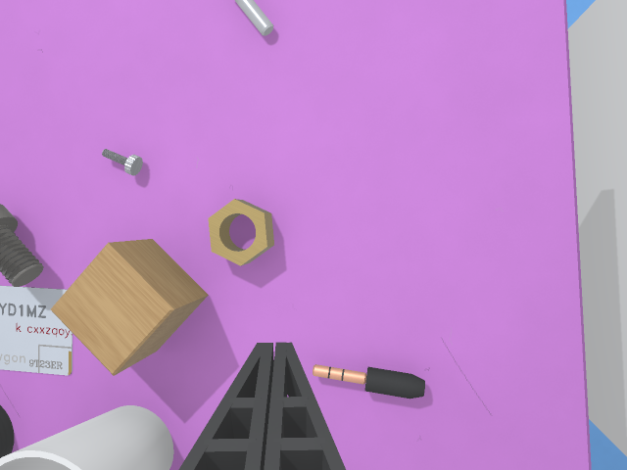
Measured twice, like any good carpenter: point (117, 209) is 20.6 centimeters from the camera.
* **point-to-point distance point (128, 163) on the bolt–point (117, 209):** 2.3 centimeters
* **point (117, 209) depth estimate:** 20.6 centimeters
